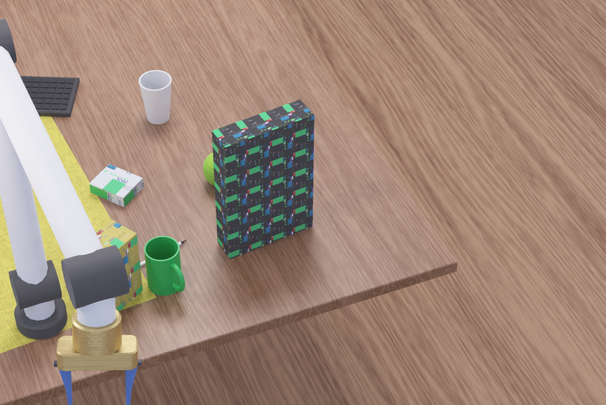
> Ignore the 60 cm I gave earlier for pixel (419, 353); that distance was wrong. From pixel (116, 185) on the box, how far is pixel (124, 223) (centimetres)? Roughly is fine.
9 cm.
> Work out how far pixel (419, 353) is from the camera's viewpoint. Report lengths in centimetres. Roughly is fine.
365 cm.
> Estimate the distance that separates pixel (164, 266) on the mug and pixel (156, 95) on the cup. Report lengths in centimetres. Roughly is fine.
52 cm.
